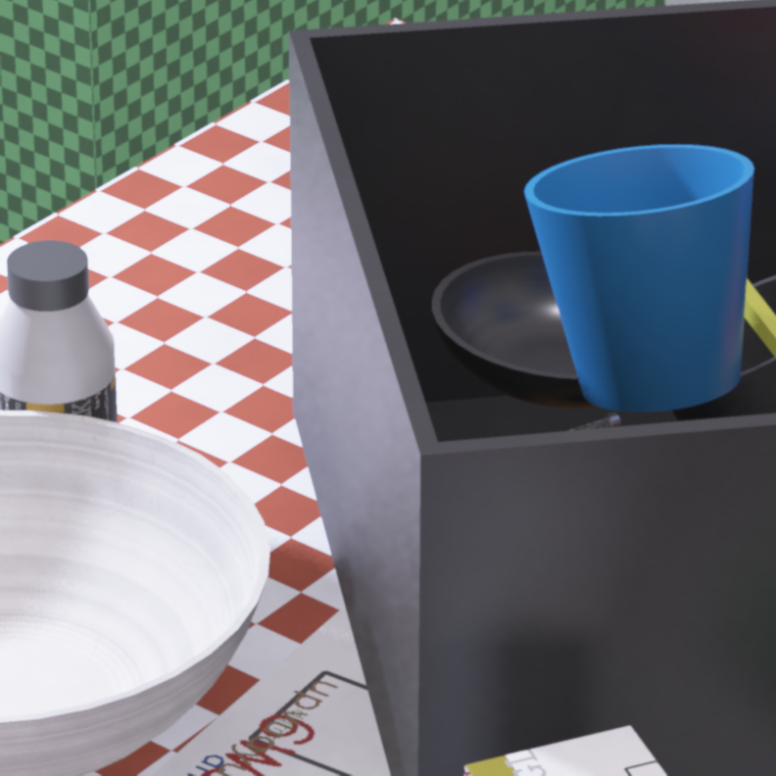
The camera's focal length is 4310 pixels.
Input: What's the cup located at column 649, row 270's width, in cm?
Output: About 7 centimeters across.
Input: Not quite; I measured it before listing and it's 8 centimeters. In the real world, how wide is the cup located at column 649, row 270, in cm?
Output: 8 centimeters, going by the figure you gave.
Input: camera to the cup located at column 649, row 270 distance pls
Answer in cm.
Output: The camera is 173 centimeters from the cup located at column 649, row 270.
